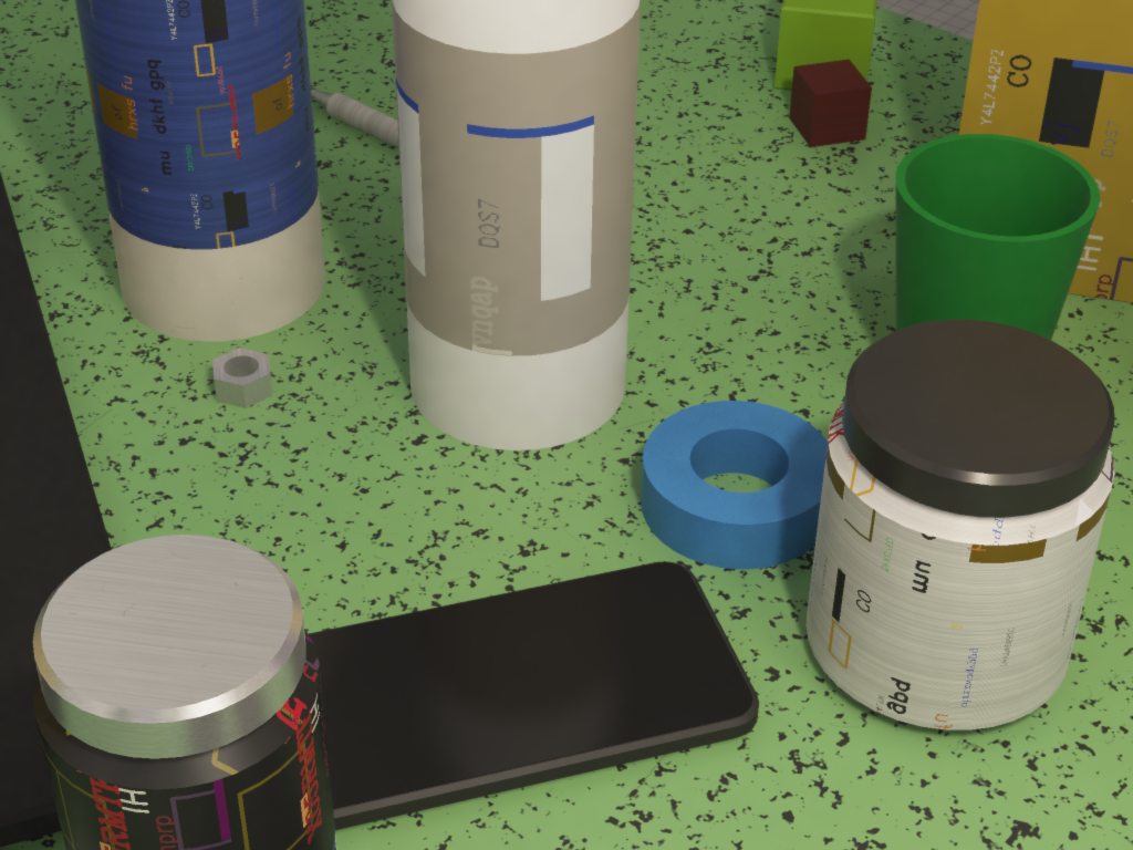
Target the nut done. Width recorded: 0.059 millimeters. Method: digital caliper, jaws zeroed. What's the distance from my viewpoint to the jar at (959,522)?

It's 524 millimeters away.

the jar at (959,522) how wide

76 millimeters

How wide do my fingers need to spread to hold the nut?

It looks closer to 18 millimeters, so I'd double-check that 0.059 millimeters.

